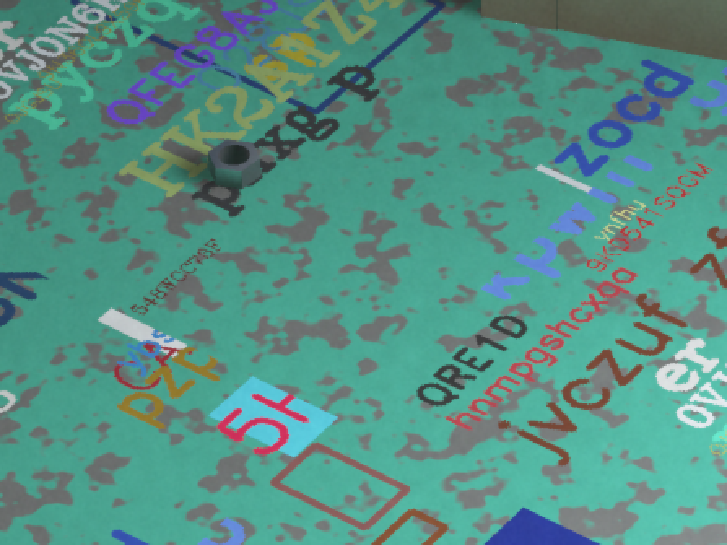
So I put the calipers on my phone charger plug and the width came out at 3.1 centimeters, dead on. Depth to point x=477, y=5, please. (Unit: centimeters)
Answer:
132.7
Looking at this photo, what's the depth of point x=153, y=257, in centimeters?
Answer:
126.5
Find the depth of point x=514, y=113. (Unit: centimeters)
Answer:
129.8
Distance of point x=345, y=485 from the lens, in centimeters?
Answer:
121.1
